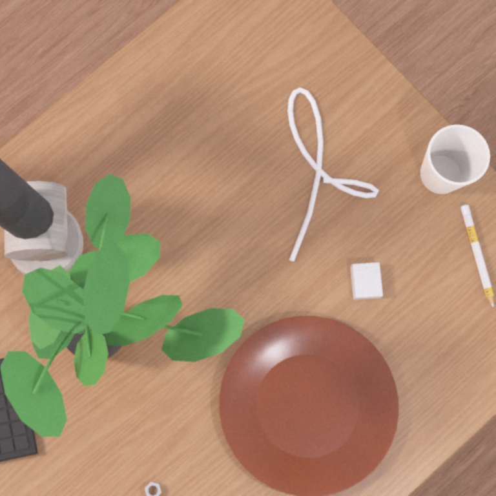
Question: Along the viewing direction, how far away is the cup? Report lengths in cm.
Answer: about 157 centimeters

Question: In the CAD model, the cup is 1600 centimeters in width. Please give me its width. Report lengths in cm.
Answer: Roughly 9 centimeters. The 1600 centimeters figure must have the wrong number or unit.

